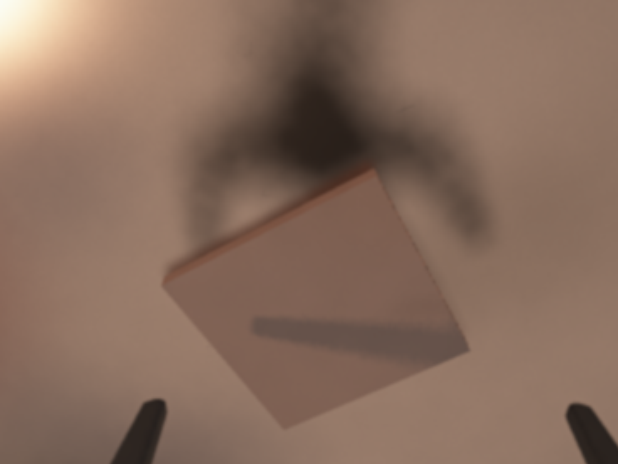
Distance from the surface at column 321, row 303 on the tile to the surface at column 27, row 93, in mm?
78
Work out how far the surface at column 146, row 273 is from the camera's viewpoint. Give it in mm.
140
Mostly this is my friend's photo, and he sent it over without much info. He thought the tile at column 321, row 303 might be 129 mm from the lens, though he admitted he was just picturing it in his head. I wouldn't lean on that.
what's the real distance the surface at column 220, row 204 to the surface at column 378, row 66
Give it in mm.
46
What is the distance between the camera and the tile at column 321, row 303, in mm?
140
